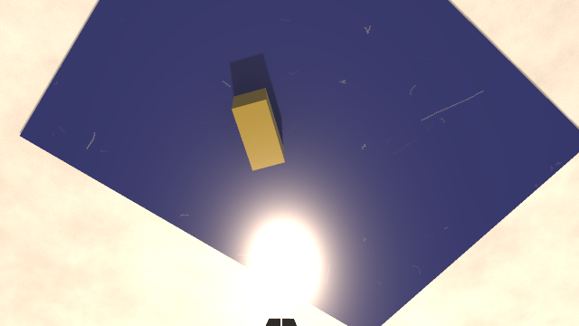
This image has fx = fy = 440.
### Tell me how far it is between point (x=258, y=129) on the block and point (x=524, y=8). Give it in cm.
About 19.7 cm.

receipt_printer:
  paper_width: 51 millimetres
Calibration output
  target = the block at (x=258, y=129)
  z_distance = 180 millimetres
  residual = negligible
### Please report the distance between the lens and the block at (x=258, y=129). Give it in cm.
18 cm.

